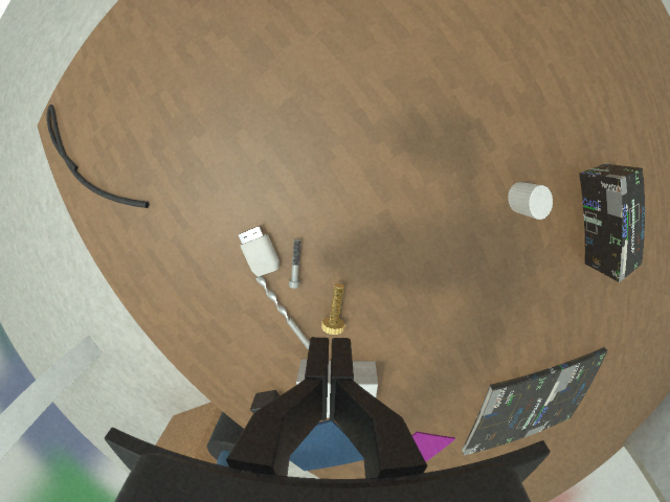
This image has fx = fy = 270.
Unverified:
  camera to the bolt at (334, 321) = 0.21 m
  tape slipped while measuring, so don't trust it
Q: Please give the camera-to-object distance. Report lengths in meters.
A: 0.211
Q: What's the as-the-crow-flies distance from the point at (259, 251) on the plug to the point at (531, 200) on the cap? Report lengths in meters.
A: 0.212
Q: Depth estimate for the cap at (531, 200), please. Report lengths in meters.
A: 0.159
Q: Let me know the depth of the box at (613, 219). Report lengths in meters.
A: 0.143
